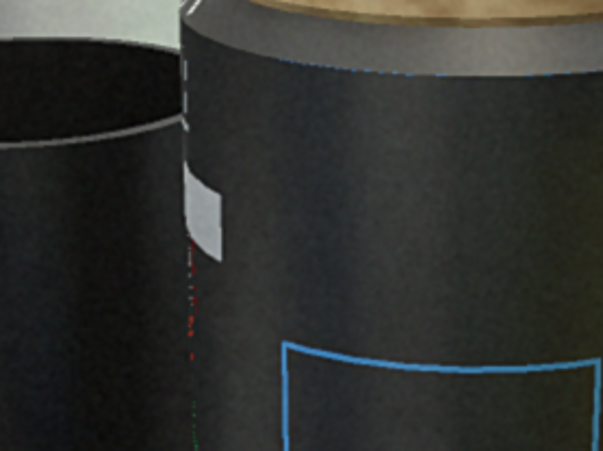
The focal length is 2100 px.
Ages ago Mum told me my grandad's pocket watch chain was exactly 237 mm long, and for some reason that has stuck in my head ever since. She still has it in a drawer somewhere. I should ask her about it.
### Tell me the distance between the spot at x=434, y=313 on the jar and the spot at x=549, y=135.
About 30 mm.

